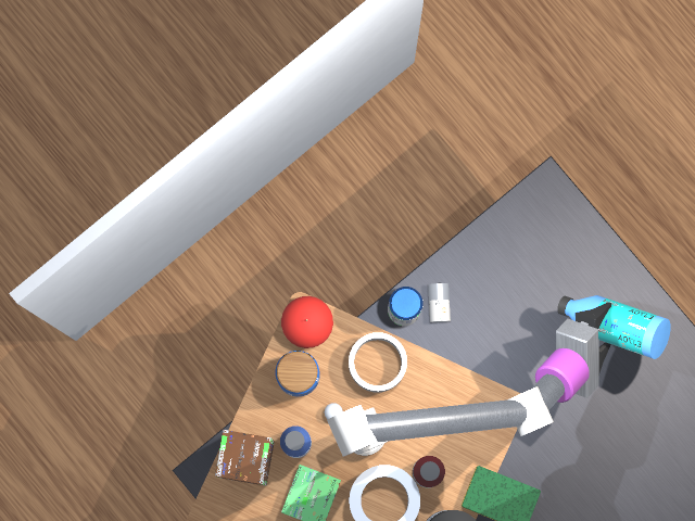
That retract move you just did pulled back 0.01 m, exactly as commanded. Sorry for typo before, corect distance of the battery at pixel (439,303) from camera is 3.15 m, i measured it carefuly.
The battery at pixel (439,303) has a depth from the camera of 3.15 m.
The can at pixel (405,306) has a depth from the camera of 3.07 m.
